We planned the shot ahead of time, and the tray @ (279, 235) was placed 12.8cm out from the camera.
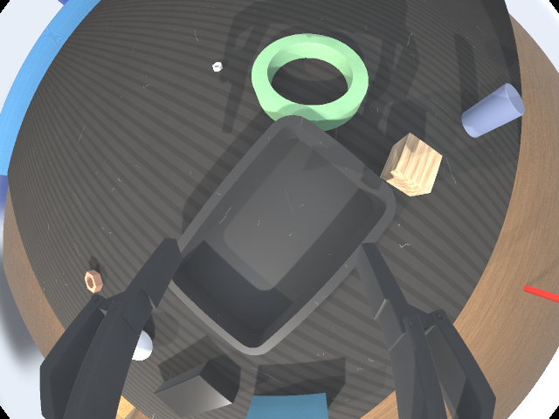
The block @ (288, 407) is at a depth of 11.1cm.
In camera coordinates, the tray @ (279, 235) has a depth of 12.8cm.
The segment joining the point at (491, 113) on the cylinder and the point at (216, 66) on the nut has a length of 21cm.
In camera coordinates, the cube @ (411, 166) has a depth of 9.9cm.
